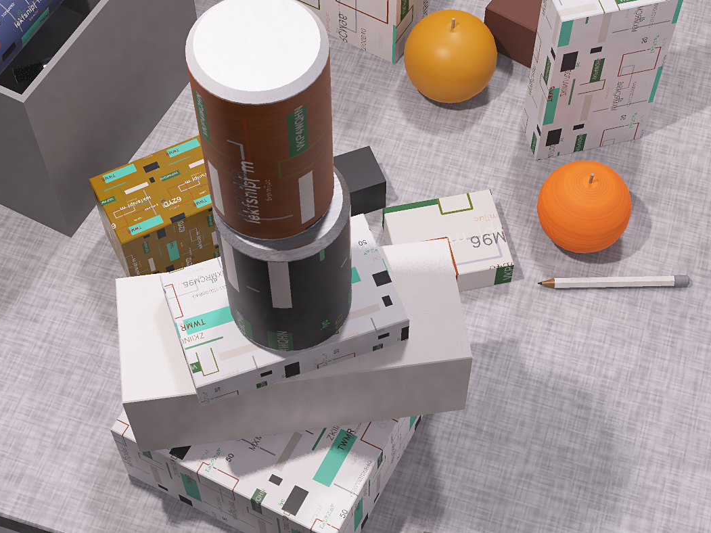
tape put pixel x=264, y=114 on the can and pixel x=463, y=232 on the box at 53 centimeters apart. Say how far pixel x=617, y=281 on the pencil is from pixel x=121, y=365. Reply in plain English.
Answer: The vector from pixel x=617, y=281 on the pencil to pixel x=121, y=365 has a length of 49.1 centimeters.
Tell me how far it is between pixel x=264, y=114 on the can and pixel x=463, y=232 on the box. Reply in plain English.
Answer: From pixel x=264, y=114 on the can to pixel x=463, y=232 on the box it is 53 centimeters.
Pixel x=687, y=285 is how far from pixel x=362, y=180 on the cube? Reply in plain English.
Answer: As the crow flies, pixel x=362, y=180 on the cube to pixel x=687, y=285 is 32.2 centimeters.
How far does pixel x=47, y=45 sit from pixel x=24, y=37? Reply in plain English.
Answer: The Euclidean distance from pixel x=24, y=37 to pixel x=47, y=45 measures 13.7 centimeters.
